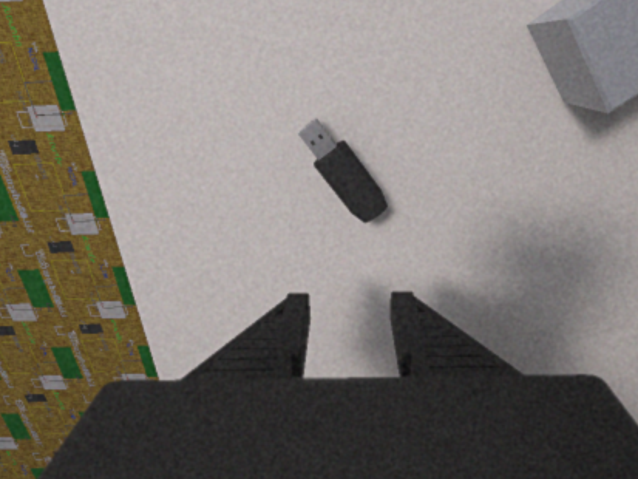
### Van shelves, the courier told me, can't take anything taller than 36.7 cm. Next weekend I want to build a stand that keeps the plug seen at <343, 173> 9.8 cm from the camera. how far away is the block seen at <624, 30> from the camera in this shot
10.2 cm

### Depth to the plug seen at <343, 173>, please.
14.3 cm

